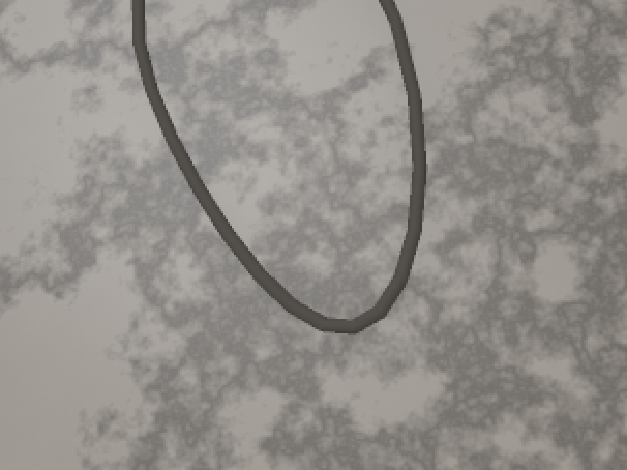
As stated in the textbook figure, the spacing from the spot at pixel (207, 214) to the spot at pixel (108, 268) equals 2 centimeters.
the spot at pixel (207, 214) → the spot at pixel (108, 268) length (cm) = 2
